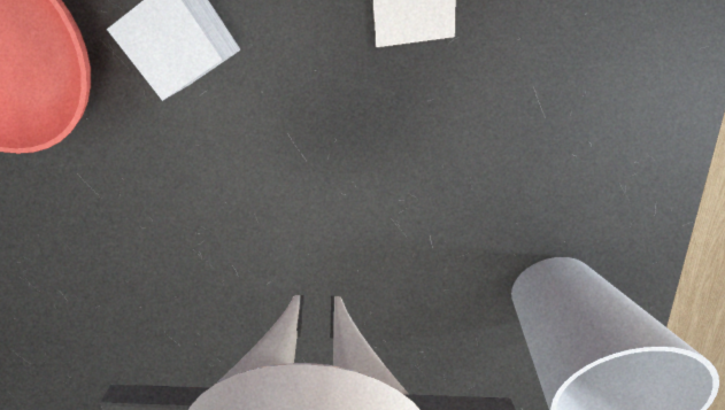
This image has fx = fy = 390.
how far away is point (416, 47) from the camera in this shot approx. 23.6 cm
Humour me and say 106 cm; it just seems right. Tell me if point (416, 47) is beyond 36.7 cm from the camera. no
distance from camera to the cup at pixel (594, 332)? approx. 24 cm
